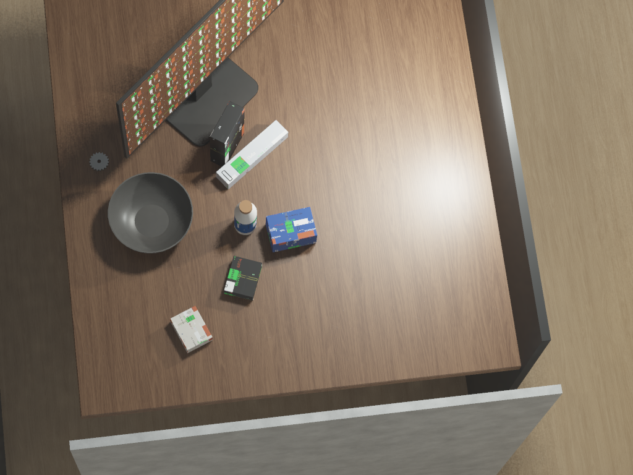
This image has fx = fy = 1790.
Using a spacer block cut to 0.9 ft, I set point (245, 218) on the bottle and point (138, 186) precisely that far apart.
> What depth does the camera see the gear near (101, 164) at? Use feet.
13.6
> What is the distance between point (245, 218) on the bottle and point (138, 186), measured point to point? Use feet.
0.9
